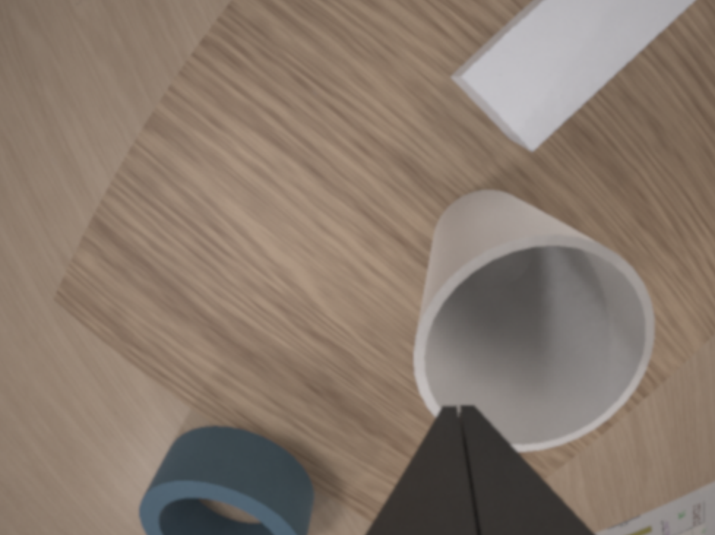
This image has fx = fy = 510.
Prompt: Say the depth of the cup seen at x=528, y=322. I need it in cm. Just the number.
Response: 20.2

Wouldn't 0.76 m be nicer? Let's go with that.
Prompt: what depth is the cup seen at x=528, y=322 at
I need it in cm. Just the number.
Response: 20.2

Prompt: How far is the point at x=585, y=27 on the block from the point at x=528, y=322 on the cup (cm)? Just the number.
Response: 12.1

